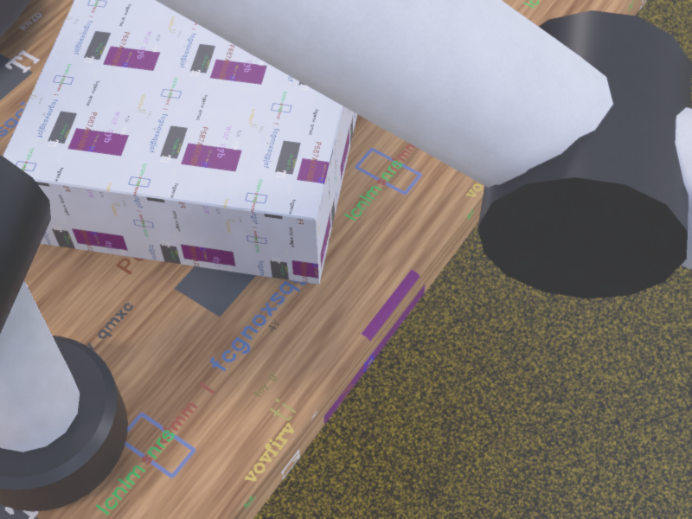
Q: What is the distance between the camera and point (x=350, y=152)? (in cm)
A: Approx. 57.9 cm.
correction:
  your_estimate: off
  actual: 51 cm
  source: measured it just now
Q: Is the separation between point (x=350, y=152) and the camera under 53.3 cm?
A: Yes.
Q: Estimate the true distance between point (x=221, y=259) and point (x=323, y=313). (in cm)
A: Approx. 5.2 cm.
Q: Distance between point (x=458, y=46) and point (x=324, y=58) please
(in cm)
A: Approx. 2.9 cm.
